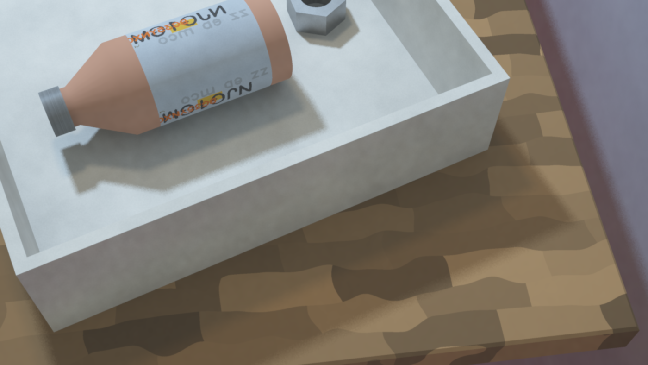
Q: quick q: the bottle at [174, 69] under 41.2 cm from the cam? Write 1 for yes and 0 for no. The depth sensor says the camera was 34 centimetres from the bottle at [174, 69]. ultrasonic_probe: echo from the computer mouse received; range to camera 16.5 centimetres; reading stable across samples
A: 1
